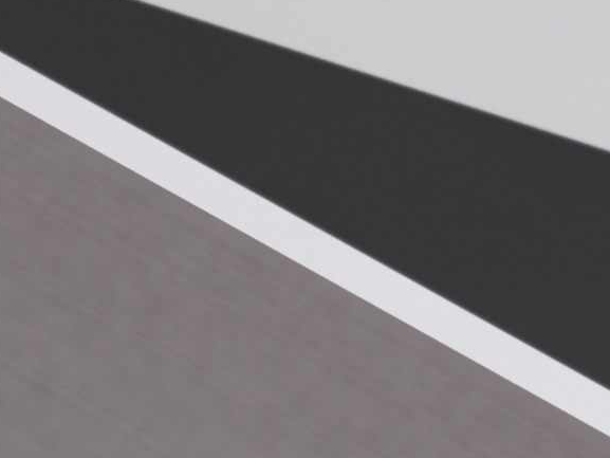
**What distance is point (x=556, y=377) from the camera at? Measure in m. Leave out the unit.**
0.253

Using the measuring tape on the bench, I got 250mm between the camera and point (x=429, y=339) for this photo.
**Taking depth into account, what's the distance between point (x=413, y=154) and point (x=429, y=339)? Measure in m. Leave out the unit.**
0.233

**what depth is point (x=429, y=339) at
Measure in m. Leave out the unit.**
0.25

